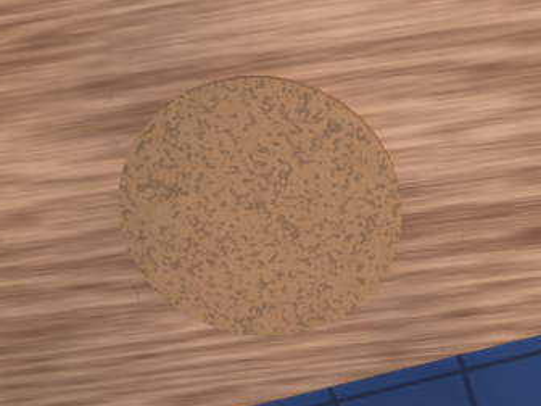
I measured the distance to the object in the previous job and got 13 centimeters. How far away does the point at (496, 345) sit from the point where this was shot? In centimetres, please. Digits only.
24
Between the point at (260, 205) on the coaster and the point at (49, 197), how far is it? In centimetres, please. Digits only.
7
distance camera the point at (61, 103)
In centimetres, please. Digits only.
22
